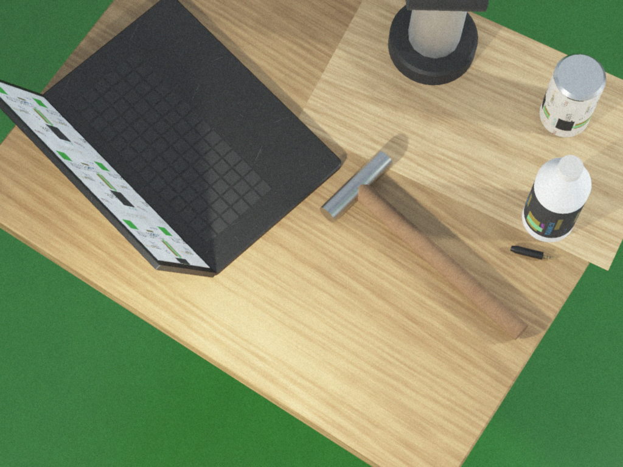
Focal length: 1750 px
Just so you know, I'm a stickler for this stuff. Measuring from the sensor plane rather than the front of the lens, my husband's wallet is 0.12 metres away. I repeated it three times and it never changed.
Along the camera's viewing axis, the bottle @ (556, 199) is 2.13 metres out.
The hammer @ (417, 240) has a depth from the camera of 2.21 metres.
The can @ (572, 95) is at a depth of 2.19 metres.
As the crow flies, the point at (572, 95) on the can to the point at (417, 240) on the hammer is 0.27 metres.
